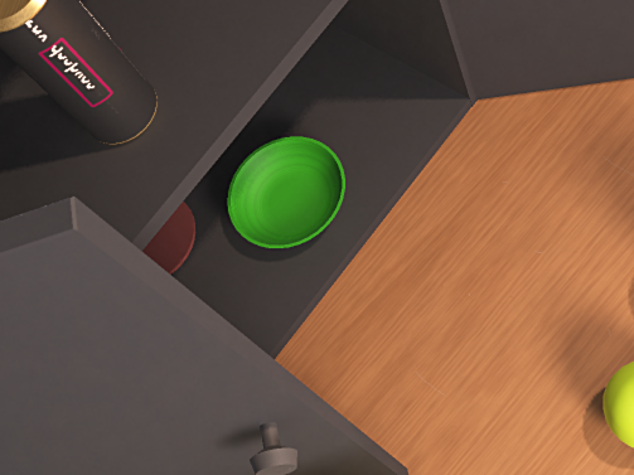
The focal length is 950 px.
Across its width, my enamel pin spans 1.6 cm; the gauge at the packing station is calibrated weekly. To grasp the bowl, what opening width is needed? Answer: Around 11.3 cm.
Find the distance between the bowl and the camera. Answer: Around 88.7 cm.
